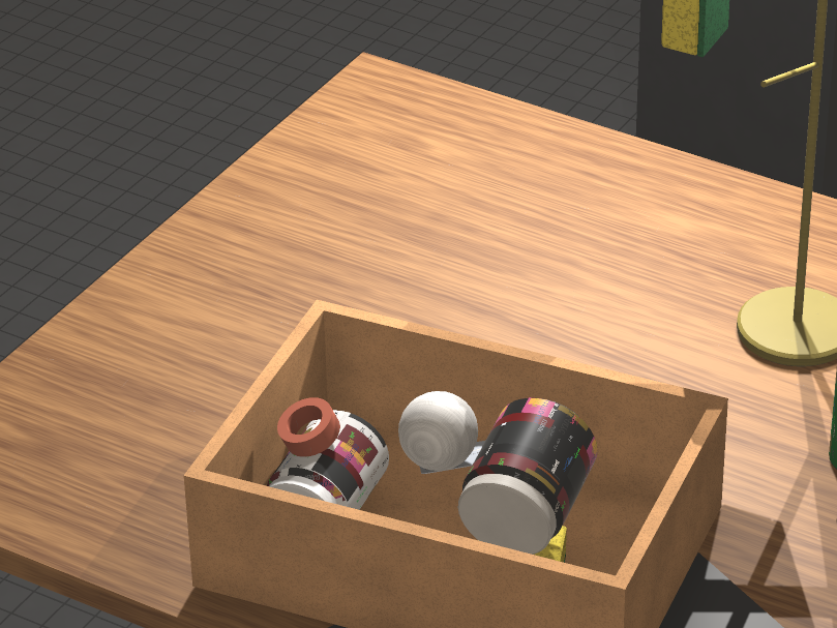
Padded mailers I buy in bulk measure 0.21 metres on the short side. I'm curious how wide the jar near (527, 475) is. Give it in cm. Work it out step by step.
Distance from the camera ≈ 239.2 cm
Opposite edges: (480, 452), (574, 499)
Size in pixels = √((574 - 480)² + (499 - 452)²) = 105 px
Focal length ≈ 2960 px
Physical size = distance from the camera · size in pixels / focal length = 239.2 · 105 / 2960 = 8.5 cm
